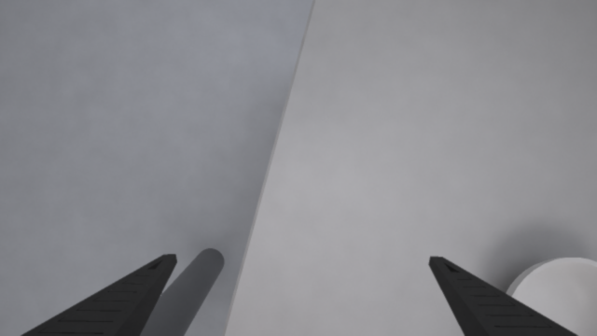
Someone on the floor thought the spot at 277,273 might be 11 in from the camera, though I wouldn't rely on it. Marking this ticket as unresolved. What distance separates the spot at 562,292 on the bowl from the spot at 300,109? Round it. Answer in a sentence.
In the real scene, the spot at 562,292 on the bowl and the spot at 300,109 are separated by 9 in, point to point.
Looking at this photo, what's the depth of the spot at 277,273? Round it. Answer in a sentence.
The spot at 277,273 has a depth from the camera of 8 in.
